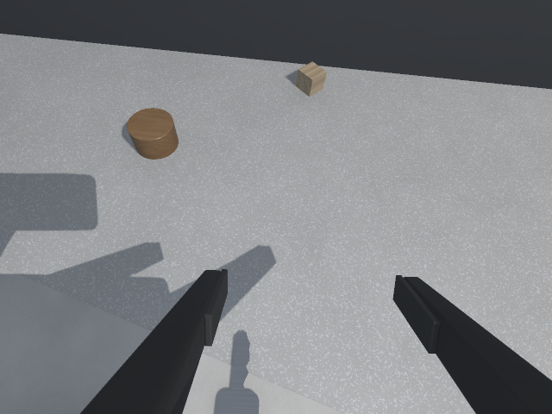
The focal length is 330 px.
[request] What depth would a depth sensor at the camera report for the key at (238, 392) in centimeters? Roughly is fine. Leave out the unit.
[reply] 17
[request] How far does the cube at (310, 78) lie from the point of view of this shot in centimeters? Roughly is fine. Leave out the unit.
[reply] 28
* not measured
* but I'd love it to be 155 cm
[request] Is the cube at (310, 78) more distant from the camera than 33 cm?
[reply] No.
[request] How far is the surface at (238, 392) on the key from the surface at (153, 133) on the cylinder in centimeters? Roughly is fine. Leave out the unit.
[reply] 18
